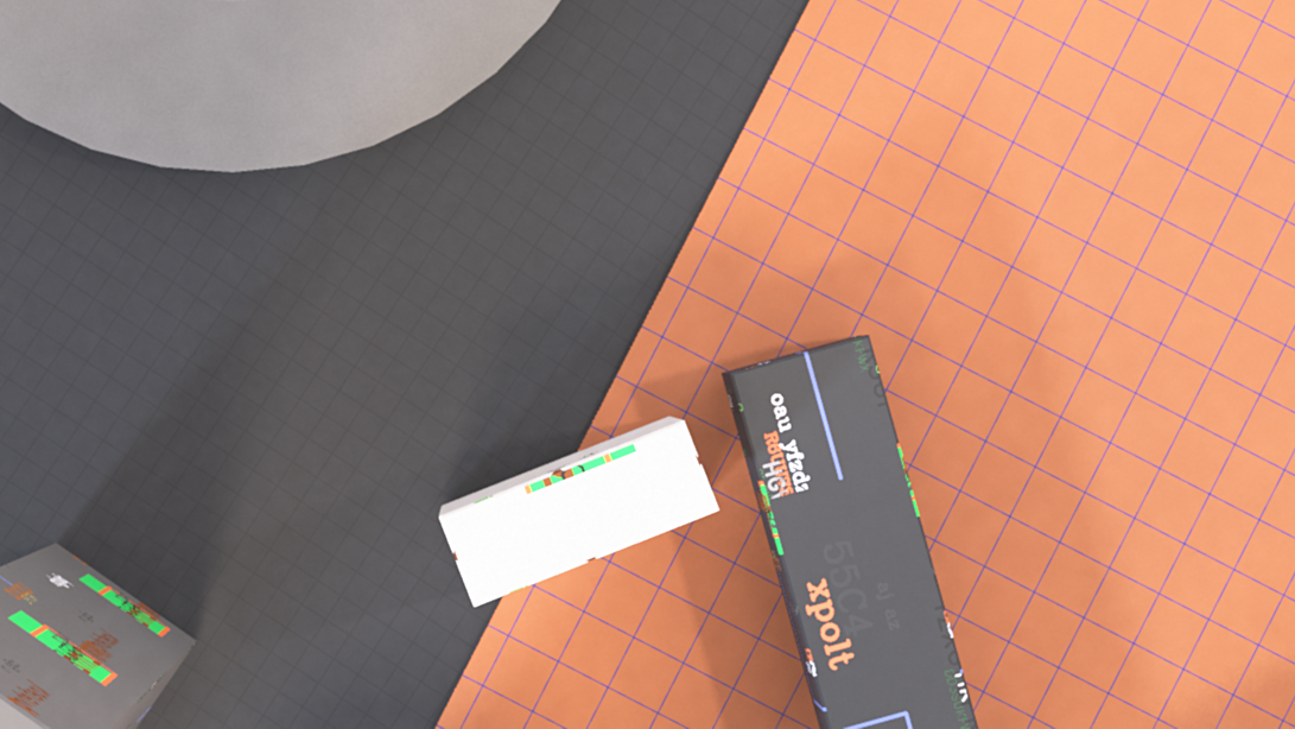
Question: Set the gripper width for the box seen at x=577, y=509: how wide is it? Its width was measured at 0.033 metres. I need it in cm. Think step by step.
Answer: Physical span = 3.3 cm (as stated)
No estimate is needed, so the answer is 3.3 cm.
